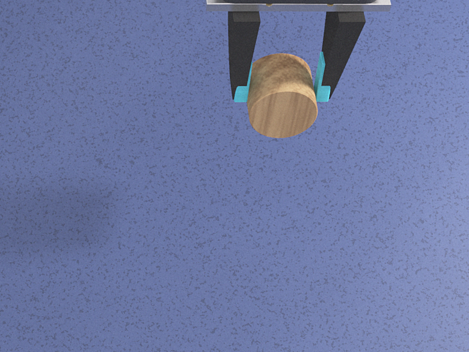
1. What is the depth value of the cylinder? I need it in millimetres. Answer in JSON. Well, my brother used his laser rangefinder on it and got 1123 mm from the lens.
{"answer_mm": 1123}
